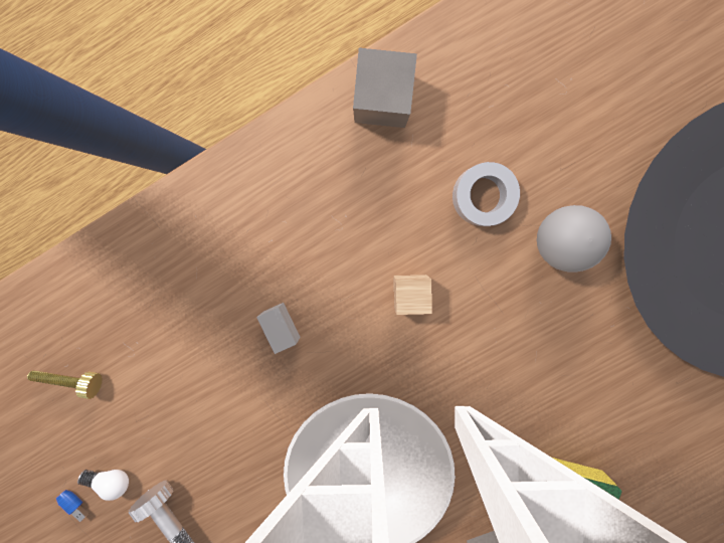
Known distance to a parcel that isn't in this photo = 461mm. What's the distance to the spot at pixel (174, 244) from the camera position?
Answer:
Close to 387mm.
